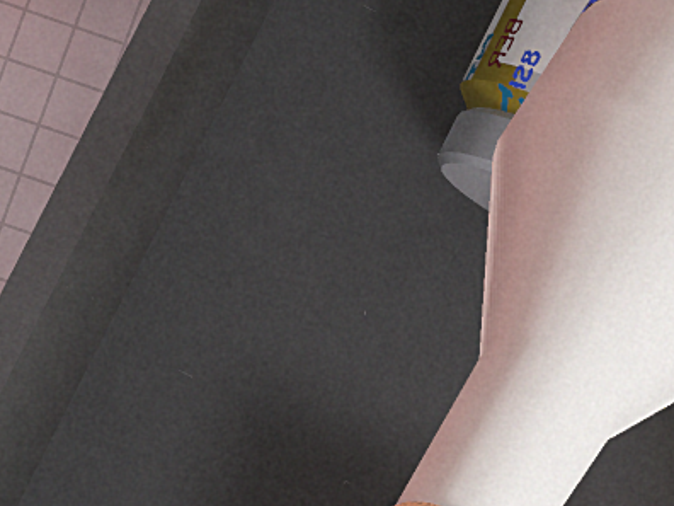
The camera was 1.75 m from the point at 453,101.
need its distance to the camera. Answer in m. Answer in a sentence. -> The depth is 1.75 m.
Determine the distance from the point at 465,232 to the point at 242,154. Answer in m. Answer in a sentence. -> It comes to 0.07 m.
